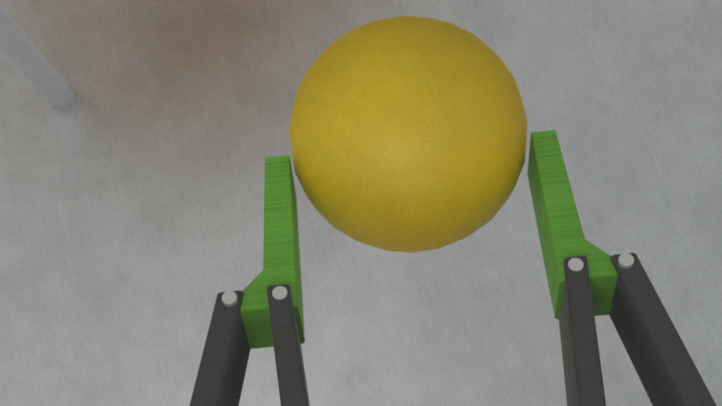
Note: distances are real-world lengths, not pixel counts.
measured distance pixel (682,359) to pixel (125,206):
1023 mm
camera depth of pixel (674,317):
1291 mm
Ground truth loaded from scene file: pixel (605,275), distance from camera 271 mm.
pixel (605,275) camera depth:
271 mm
